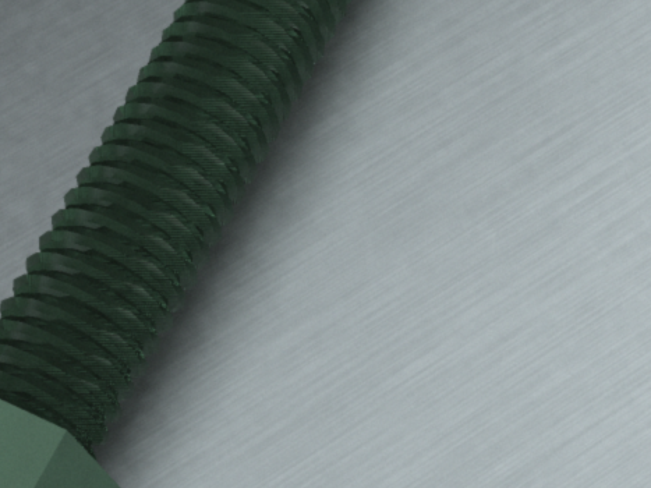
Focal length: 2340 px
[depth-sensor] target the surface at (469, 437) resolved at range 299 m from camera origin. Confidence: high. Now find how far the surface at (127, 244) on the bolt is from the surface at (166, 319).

12 mm

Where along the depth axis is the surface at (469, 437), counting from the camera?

Roughly 299 mm. The 299 m figure must have the wrong number or unit.

